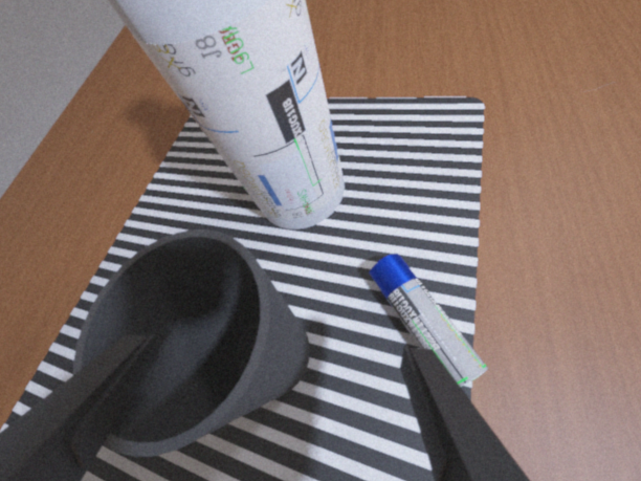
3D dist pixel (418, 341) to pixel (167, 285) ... 4.8 inches.
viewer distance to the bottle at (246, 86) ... 4.3 inches.
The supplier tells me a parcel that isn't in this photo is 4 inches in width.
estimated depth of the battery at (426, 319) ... 5.6 inches.
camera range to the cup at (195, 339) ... 5.6 inches.
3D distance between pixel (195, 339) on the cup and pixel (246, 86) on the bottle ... 4.7 inches.
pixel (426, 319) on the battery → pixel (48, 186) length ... 15.2 inches.
